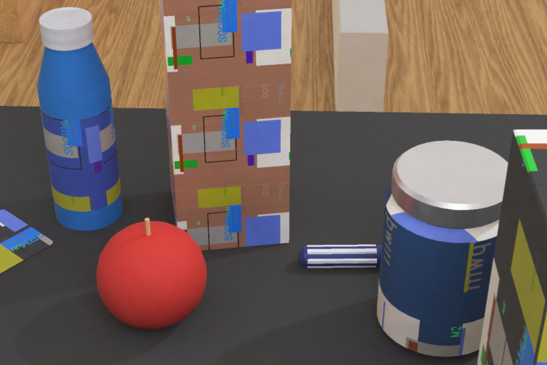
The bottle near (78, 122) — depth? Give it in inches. ~24.3 inches
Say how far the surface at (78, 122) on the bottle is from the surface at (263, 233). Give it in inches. ~5.1 inches
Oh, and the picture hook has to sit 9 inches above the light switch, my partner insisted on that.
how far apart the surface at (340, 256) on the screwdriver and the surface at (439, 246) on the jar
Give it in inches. ~4.5 inches
